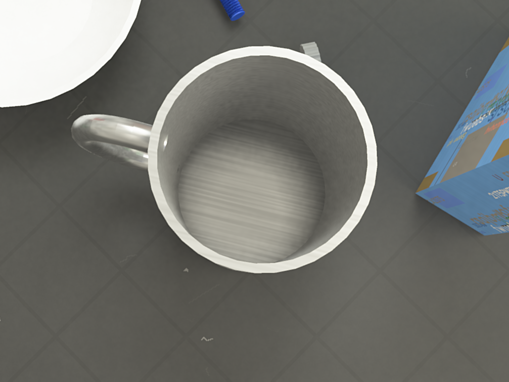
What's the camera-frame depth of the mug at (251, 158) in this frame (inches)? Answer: 13.5
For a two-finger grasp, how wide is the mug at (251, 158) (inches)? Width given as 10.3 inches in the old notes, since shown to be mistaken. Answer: 2.9
